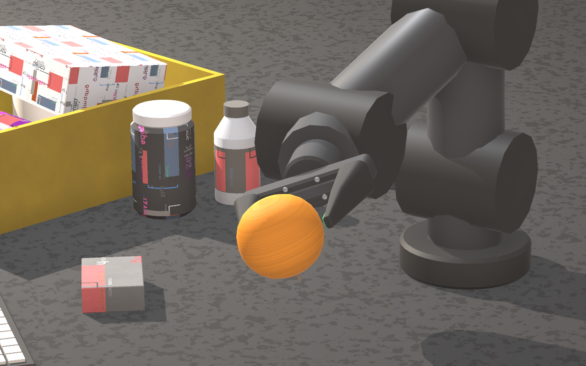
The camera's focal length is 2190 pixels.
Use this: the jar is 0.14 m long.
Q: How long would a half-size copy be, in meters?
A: 0.07
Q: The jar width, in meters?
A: 0.07
